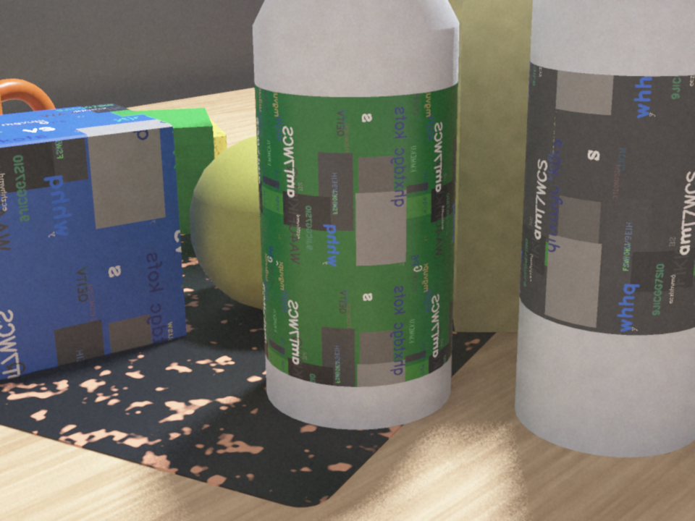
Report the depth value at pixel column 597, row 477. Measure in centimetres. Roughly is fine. I'd estimate 30 cm.
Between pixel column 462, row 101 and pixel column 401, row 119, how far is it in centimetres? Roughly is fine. My estimate is 8 cm.
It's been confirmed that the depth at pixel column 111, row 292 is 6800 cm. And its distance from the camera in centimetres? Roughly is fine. I think there's been a mix-up: it looks like 38 cm, not 6800 cm.
